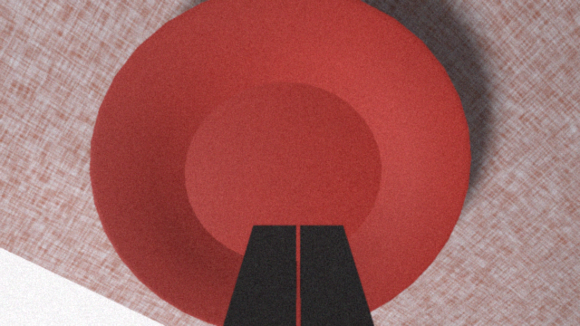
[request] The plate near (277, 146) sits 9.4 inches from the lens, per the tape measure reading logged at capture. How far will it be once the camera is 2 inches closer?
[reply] 7.4 inches
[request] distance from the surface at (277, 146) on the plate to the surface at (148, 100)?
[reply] 3.5 inches
